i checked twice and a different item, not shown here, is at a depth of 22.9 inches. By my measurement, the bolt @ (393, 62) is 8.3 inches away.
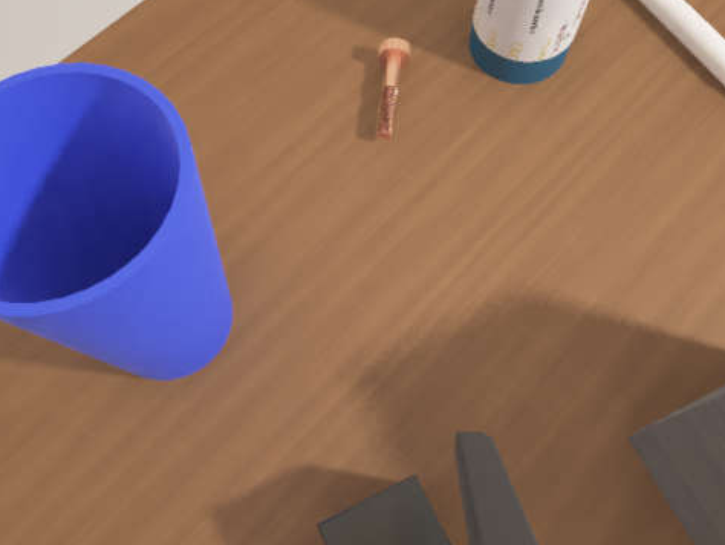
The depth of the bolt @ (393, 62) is 8.3 inches.
